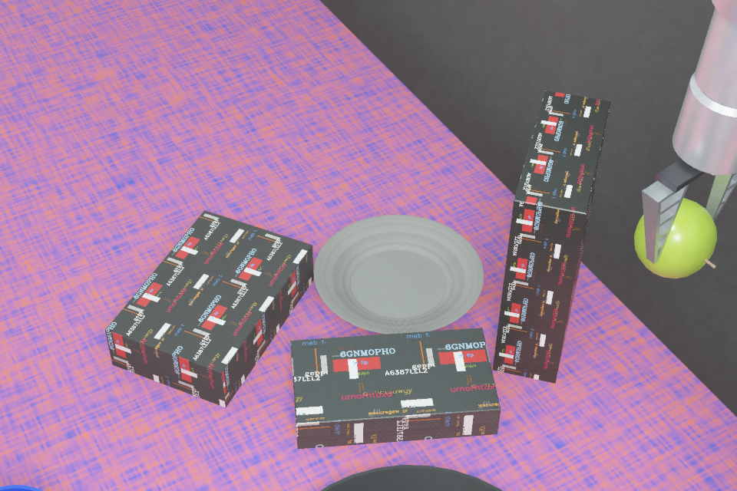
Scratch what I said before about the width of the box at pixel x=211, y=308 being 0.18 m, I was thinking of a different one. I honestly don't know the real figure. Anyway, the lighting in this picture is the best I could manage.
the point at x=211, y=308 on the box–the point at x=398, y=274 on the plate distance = 0.2 m
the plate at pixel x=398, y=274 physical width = 0.17 m
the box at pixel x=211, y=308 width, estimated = 0.13 m
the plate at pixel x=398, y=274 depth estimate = 1.19 m
